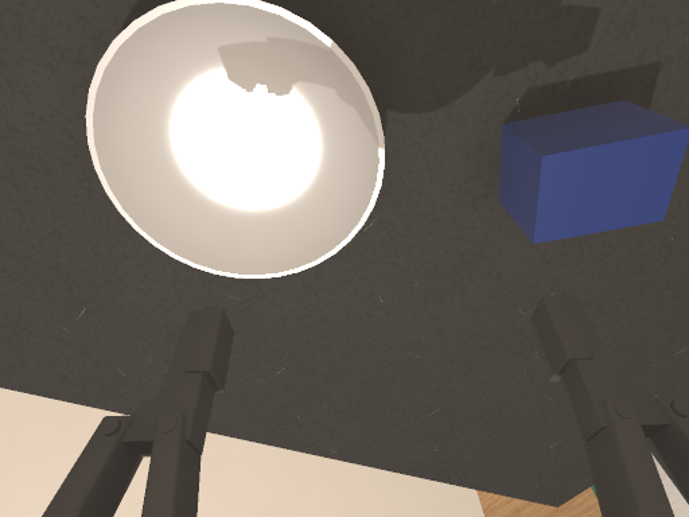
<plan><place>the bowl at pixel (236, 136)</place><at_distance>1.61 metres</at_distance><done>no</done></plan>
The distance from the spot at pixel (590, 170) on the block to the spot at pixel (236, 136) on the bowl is 0.19 metres.
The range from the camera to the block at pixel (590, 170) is 0.2 metres.
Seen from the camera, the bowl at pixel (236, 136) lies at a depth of 0.23 metres.
